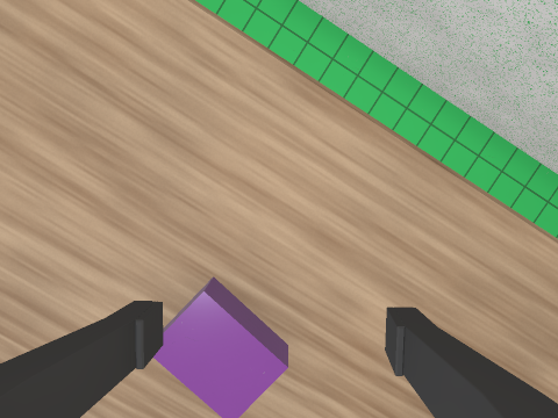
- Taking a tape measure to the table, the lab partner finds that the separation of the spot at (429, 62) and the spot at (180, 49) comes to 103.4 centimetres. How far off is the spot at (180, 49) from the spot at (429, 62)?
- 103.4 centimetres
